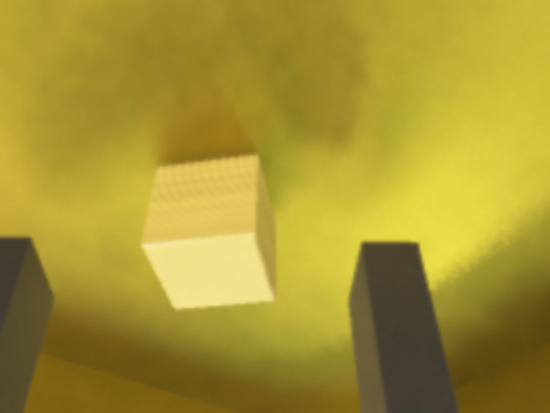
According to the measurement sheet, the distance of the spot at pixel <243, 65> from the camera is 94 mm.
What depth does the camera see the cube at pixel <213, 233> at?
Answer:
About 97 mm.
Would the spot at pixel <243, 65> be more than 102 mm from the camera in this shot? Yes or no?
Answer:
No.
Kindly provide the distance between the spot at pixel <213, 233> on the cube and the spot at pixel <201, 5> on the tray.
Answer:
About 35 mm.
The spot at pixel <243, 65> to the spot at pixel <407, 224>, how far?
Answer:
About 49 mm.
